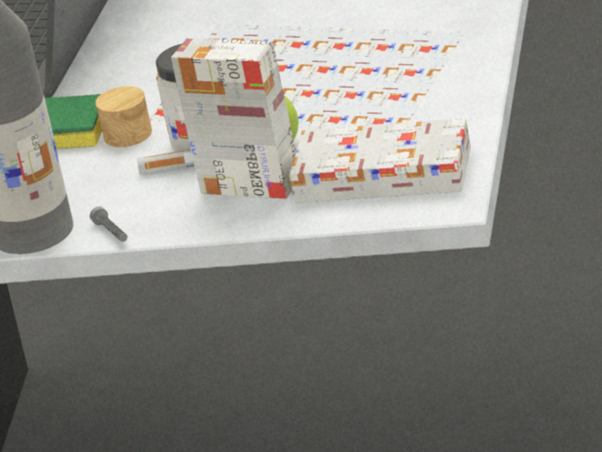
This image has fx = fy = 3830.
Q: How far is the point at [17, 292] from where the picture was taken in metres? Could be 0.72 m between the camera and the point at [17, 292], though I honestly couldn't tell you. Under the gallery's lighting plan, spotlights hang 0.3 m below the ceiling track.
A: ~5.36 m.
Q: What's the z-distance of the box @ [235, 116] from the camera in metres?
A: ~3.93 m.
